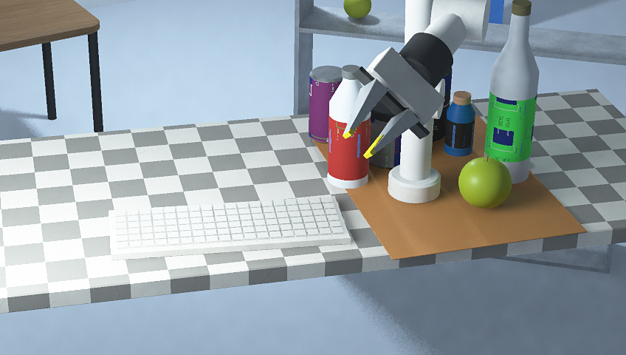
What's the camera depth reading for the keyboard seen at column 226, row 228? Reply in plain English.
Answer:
Seen from the camera, the keyboard seen at column 226, row 228 lies at a depth of 2.02m.
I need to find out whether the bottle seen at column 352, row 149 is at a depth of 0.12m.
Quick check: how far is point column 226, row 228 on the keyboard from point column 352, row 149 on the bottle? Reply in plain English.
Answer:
Taking depth into account, point column 226, row 228 on the keyboard and point column 352, row 149 on the bottle are 0.26m apart.
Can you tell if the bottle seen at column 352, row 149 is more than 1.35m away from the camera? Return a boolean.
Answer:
True
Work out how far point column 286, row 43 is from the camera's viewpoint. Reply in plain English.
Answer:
The camera is separated from point column 286, row 43 by 4.89m.
